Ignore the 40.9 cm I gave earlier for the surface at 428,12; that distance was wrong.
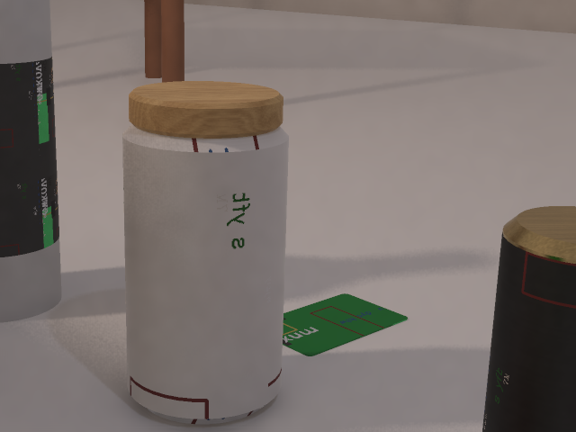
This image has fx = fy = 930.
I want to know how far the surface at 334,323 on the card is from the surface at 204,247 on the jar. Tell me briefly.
17 cm
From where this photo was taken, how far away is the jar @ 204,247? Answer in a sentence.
I'd say 40.4 cm.
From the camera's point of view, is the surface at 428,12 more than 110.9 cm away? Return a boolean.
true
